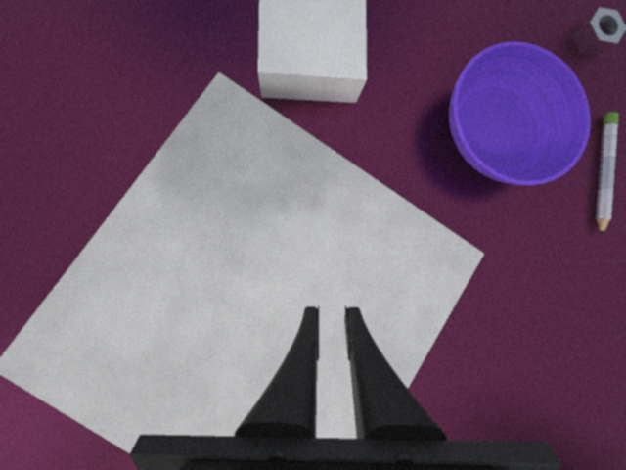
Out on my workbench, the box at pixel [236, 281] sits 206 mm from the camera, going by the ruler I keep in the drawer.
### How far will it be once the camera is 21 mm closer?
It works out to 185 mm.

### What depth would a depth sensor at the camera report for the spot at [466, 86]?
Depth: 248 mm.

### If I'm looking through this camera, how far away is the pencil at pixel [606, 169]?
It's 264 mm away.

